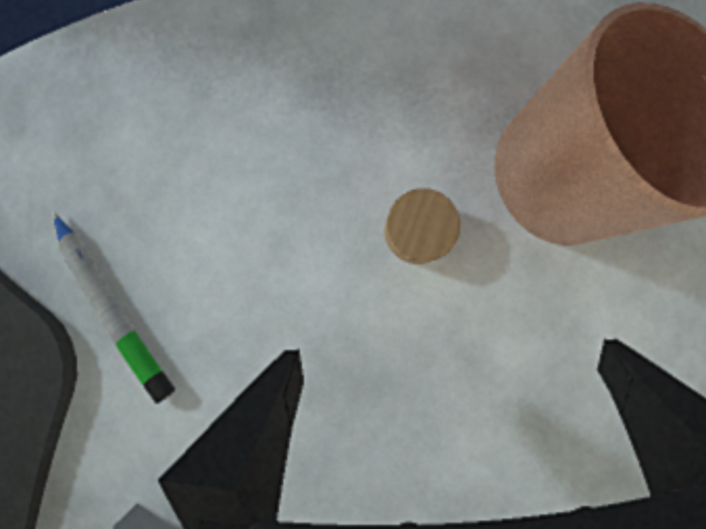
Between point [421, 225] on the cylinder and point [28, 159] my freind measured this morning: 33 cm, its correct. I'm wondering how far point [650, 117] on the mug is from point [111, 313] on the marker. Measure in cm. 39.5
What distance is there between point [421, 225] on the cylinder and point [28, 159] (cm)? 33
